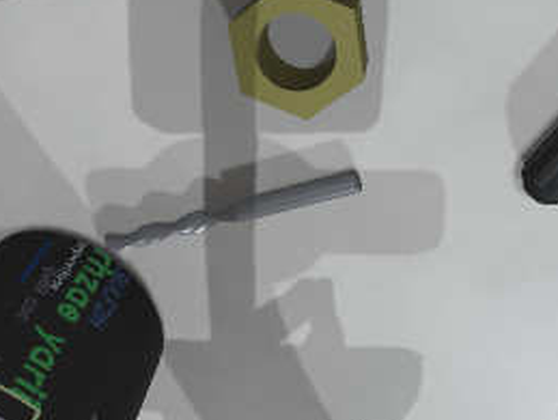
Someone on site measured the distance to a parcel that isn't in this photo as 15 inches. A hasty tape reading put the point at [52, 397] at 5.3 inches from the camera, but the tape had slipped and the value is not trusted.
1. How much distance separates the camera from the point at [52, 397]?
7.3 inches
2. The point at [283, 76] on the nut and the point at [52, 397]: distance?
4.2 inches
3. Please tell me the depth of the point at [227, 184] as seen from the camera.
8.6 inches
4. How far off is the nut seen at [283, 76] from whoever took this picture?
7.3 inches
